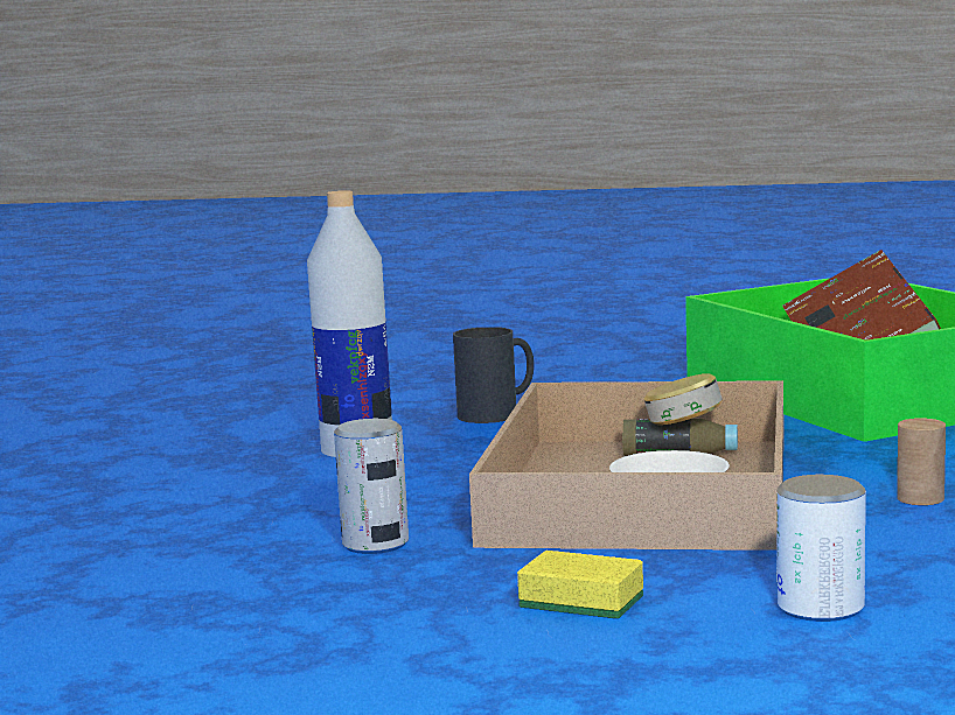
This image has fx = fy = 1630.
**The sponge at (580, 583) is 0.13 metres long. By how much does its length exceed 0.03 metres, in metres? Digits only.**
0.1

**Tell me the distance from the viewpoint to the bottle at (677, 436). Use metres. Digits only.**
2.22

